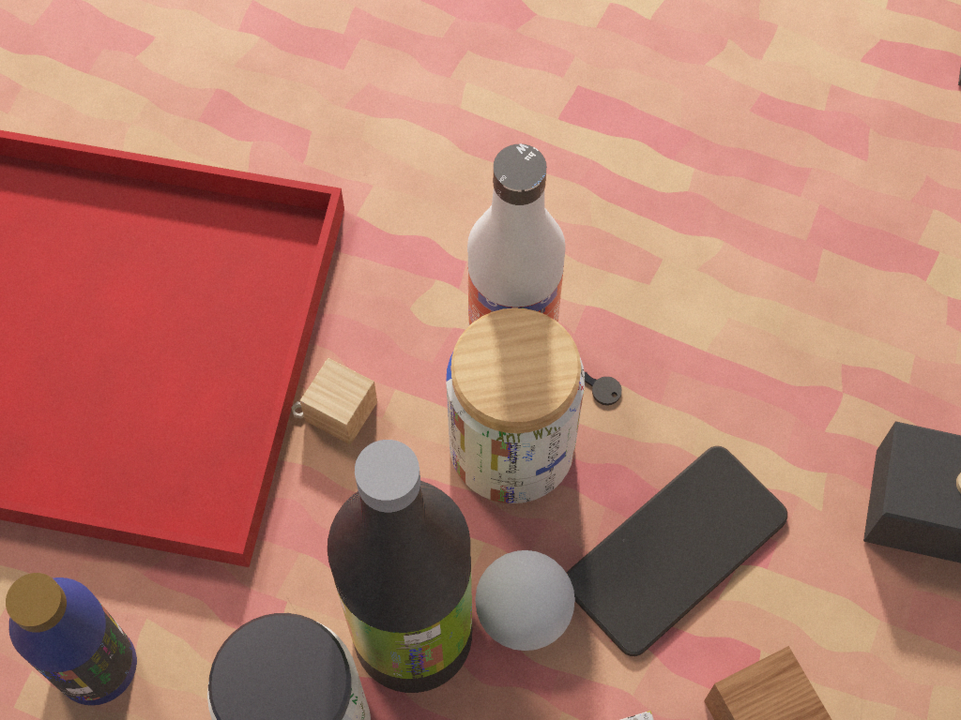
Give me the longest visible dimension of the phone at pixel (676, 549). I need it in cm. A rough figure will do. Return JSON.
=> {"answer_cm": 15}
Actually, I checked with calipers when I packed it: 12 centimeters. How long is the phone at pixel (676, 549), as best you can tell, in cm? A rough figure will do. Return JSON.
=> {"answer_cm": 12}
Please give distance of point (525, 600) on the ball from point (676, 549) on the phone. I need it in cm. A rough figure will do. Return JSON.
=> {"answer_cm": 10}
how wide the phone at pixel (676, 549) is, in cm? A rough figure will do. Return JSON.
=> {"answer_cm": 6}
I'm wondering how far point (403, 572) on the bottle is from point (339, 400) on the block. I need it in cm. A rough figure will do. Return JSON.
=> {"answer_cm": 21}
